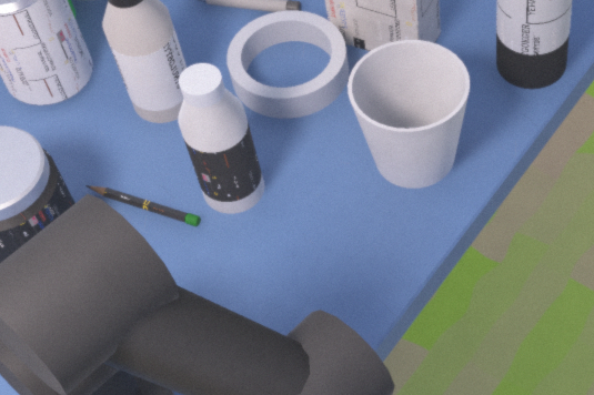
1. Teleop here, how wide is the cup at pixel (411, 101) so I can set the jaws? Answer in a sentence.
My estimate is 8.7 cm.
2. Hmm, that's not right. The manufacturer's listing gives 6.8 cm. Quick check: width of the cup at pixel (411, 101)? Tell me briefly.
6.8 cm
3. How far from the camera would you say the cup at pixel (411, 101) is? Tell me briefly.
72.1 cm.
